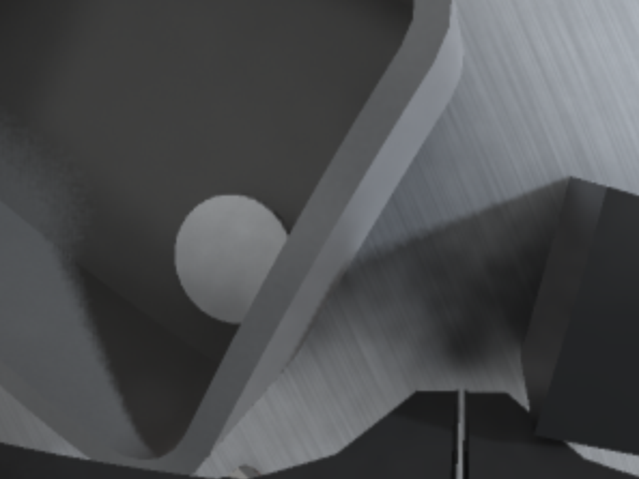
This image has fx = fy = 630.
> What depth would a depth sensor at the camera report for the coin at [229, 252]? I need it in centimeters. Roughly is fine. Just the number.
11
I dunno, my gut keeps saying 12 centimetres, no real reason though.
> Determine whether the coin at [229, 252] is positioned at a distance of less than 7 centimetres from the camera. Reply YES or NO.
NO
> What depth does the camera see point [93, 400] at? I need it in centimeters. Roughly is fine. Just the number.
9
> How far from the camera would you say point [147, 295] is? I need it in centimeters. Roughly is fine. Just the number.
12
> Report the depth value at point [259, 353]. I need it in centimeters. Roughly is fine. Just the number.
7
